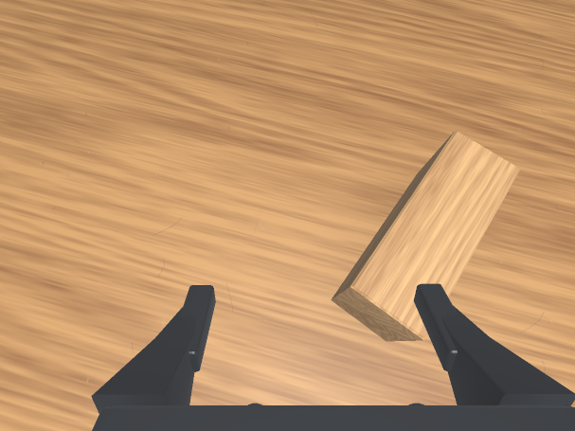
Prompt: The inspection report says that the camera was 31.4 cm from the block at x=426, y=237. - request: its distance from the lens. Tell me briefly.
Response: No need to estimate: it's 31.4 cm.

